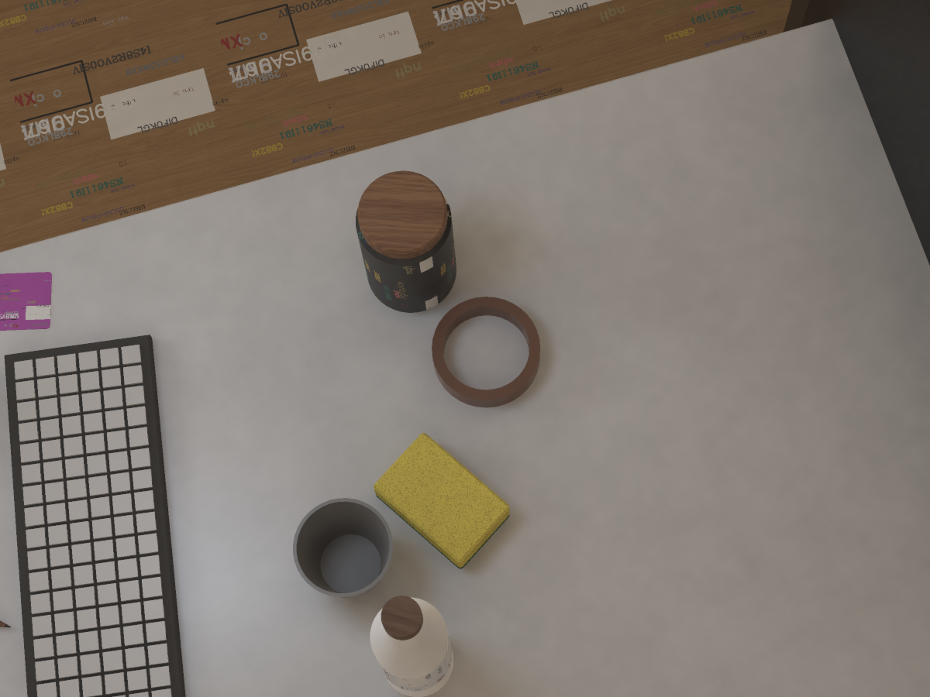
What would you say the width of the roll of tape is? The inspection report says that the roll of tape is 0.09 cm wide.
That 0.09 cm doesn't fit this picture. I'd estimate 0.09 metres.
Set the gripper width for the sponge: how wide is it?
It measures about 0.07 metres.
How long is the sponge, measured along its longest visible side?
Approximately 0.1 metres.
